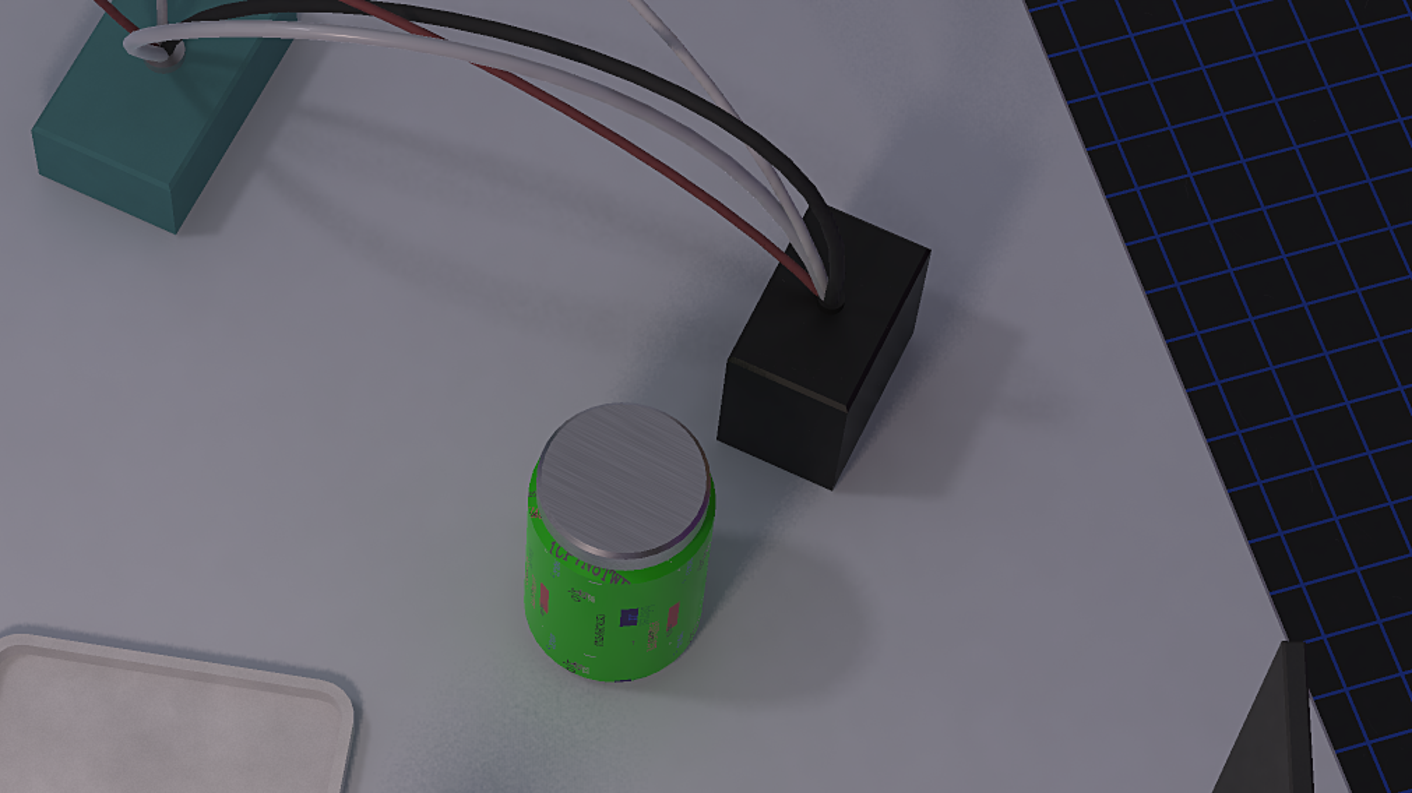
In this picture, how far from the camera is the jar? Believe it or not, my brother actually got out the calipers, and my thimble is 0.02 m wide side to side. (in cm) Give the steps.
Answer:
Physical span ~ 7.6 cm
Opposite edges: (527, 534), (710, 549)
Span in pixels = sqrt((710 - 527)**2 + (549 - 534)**2) = 184 px
Focal length ~ 4120 px
Depth = focal length * physical span / span in pixels = 4120 * 7.6 / 184 = 170.2 cm
